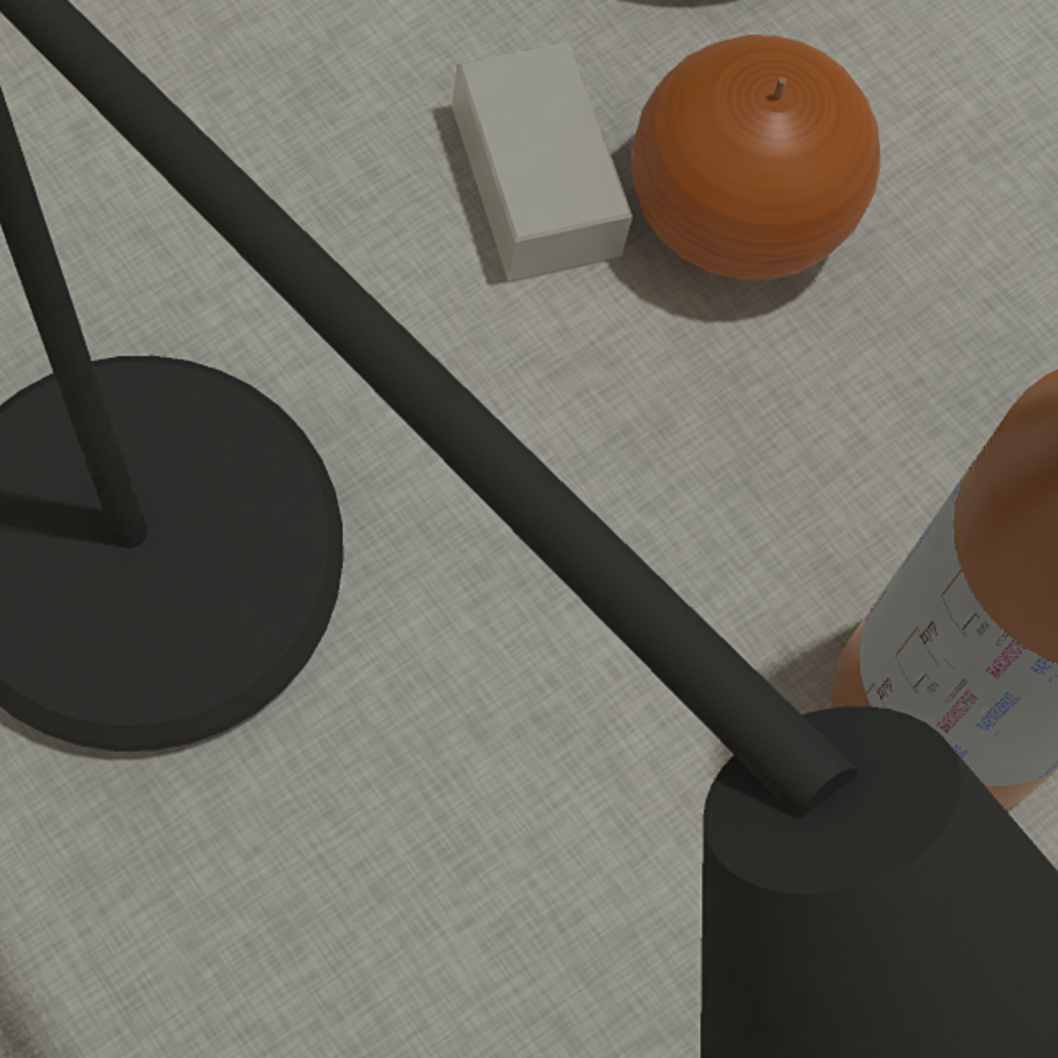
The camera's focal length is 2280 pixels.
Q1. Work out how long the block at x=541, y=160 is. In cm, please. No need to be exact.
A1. 8 cm

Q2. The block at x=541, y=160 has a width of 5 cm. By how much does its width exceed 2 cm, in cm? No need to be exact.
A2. 3 cm

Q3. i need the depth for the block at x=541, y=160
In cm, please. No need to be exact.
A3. 86 cm

